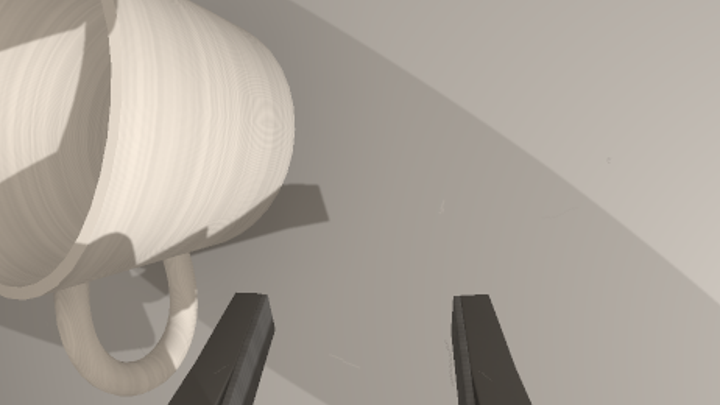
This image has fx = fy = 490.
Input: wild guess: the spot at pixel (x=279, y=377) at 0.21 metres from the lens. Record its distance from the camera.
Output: 0.174 metres
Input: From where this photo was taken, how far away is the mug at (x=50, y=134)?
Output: 0.151 metres
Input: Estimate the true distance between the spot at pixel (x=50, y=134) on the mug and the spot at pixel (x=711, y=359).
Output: 0.249 metres
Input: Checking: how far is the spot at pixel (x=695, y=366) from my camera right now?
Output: 0.135 metres
